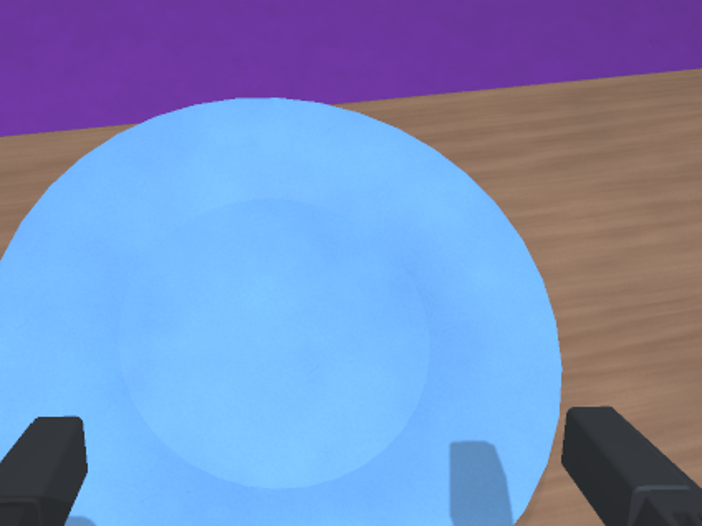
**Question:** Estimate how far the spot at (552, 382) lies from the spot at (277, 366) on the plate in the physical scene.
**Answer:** 8.5 cm

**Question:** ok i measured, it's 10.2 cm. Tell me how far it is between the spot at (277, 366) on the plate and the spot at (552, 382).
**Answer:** 10.2 cm

